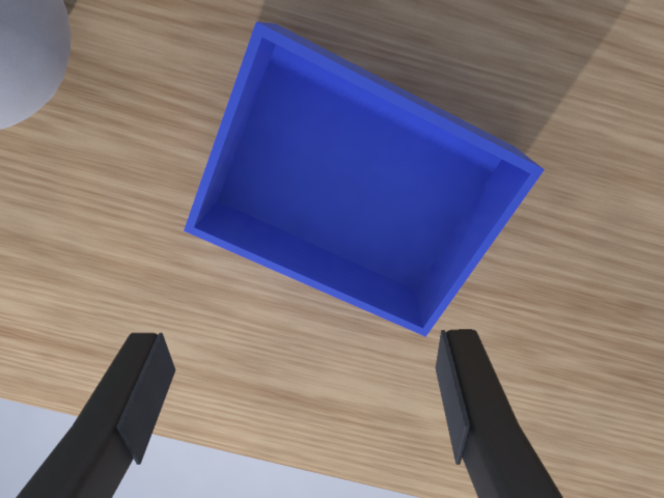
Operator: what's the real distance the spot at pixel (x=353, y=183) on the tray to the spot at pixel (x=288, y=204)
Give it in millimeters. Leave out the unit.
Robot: 29
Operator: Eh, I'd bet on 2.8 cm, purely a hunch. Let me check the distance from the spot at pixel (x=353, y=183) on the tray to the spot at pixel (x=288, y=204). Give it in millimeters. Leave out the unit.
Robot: 29
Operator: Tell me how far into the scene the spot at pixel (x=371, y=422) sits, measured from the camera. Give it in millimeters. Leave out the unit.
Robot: 243
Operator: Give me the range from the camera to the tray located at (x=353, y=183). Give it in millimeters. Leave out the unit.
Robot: 182
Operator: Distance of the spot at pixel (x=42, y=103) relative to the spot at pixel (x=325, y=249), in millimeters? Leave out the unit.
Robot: 115
